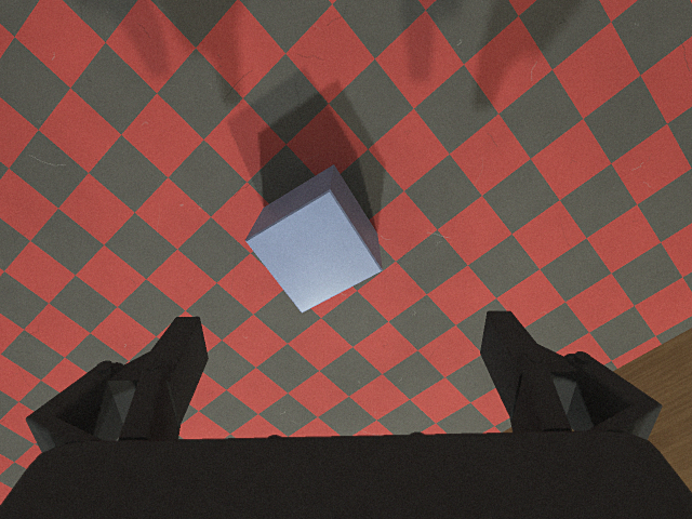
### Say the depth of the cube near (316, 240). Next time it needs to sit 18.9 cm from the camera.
19.9 cm

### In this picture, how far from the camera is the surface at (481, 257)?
25.4 cm

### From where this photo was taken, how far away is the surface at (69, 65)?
21.1 cm

